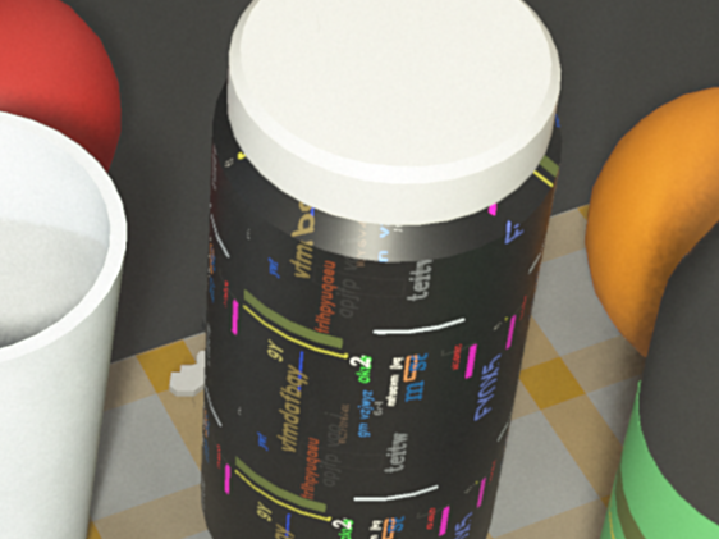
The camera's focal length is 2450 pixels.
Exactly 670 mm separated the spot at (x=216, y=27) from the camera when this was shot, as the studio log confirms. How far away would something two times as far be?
1340 mm.
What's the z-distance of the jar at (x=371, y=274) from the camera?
About 454 mm.
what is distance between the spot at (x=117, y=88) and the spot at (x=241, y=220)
About 145 mm.
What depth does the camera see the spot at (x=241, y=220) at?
About 463 mm.
